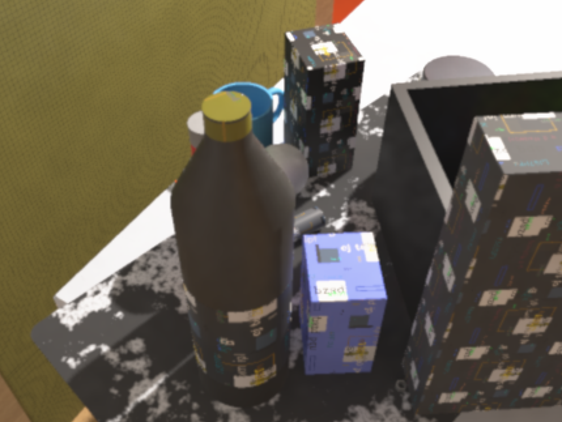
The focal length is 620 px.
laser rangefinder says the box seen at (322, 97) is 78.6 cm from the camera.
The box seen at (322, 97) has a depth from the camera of 78.6 cm.
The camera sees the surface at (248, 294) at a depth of 50.2 cm.
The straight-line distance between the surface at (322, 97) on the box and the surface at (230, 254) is 38 cm.
